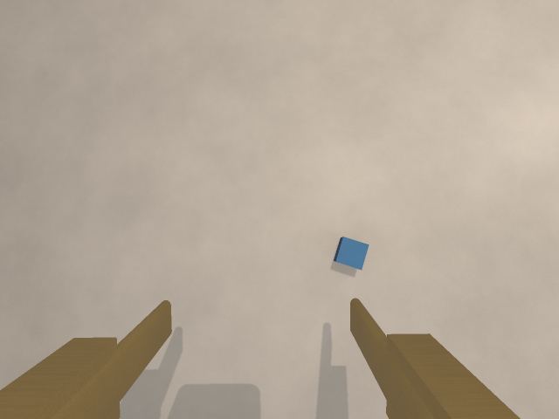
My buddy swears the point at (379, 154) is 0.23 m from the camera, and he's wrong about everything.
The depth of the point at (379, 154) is 0.24 m.
